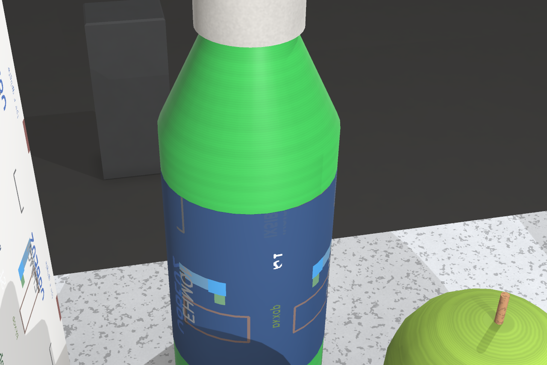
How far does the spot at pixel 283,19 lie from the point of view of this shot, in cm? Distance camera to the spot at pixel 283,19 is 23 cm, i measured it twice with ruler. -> 23 cm
